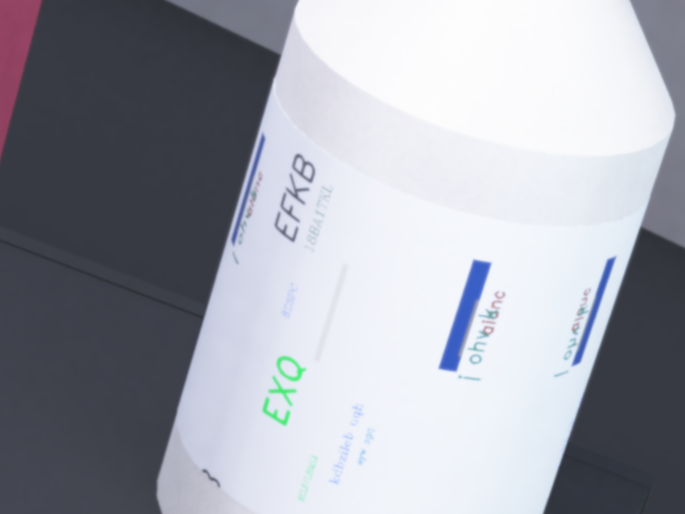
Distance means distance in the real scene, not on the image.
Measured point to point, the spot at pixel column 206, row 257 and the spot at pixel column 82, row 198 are 0.14 m apart.
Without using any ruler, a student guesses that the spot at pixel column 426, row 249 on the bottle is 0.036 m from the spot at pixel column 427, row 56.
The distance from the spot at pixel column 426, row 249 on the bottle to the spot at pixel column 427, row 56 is 0.033 m.
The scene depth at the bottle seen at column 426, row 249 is 0.685 m.
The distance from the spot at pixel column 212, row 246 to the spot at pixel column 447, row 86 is 3.186 m.
